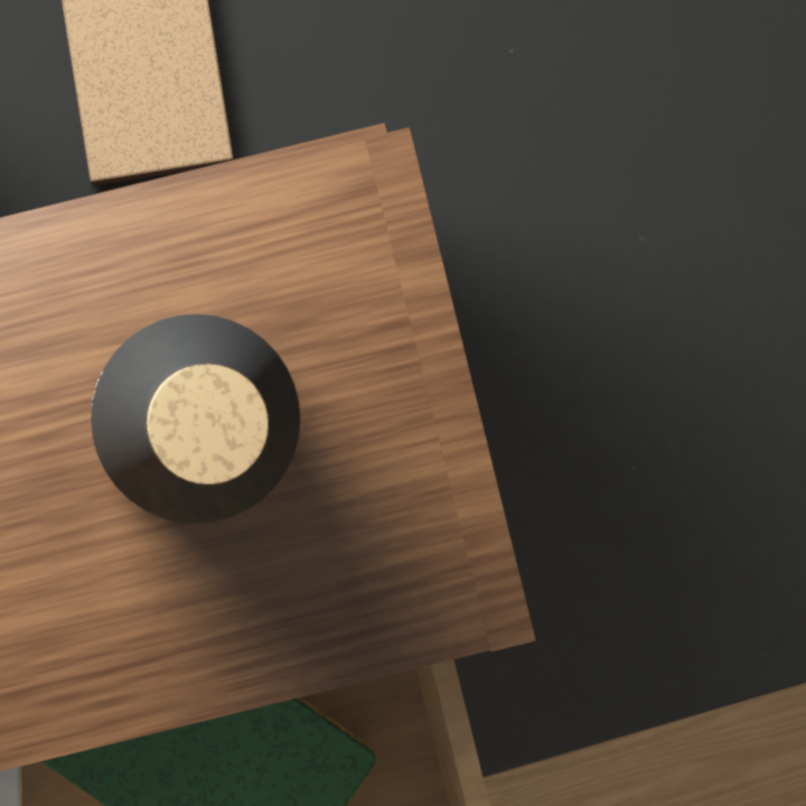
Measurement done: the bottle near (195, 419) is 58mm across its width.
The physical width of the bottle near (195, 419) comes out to 58mm.
